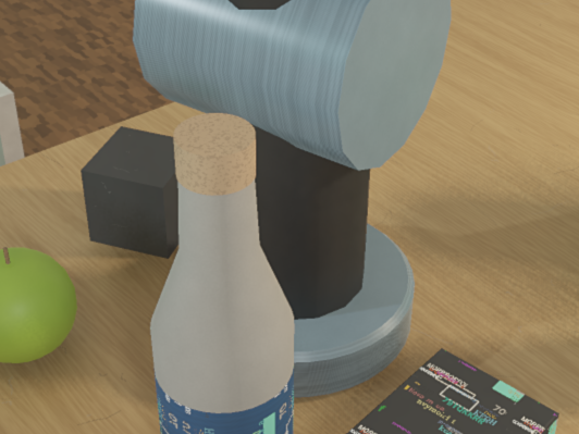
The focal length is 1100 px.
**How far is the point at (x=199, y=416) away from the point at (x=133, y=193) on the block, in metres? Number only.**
0.266

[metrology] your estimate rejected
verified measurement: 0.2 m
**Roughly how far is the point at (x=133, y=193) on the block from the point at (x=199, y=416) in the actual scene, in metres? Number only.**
0.2

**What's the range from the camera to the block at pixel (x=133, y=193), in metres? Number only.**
0.522

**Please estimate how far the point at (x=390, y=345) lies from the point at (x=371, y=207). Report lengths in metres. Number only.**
0.122

